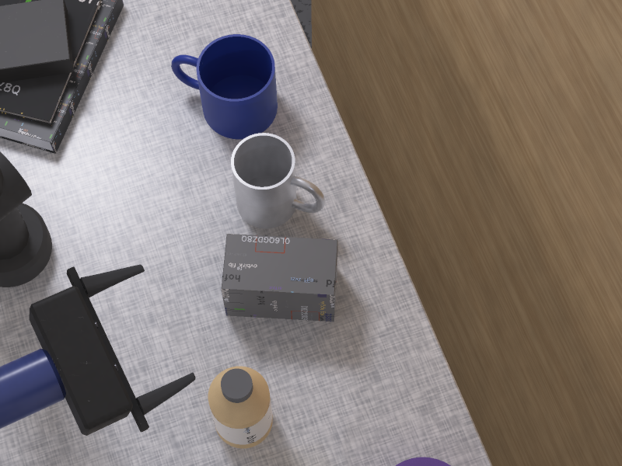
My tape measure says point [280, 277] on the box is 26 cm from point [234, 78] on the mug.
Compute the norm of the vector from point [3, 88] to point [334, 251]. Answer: 38 cm.
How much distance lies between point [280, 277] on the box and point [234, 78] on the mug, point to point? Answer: 26 cm.
